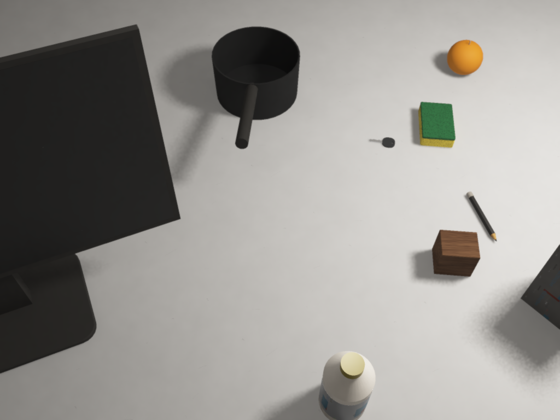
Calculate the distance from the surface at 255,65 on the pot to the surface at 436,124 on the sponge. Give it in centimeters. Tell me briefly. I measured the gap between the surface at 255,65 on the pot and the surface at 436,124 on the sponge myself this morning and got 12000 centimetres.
That 12000 centimetres doesn't fit this picture. I'd estimate 40 centimetres.
